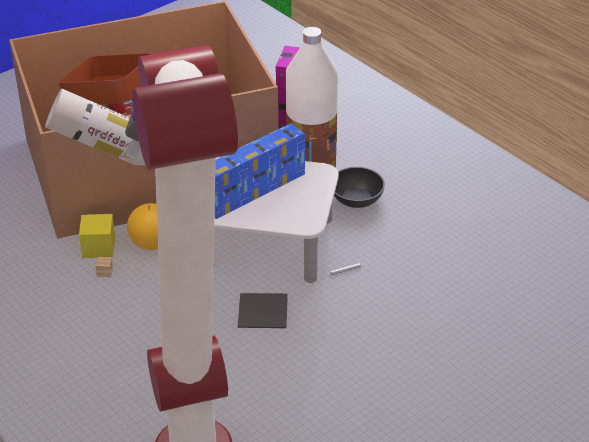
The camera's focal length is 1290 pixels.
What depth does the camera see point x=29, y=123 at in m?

2.2

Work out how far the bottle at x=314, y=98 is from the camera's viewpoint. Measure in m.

2.1

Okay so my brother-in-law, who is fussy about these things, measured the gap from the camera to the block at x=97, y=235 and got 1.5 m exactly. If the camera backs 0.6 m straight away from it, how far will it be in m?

2.1

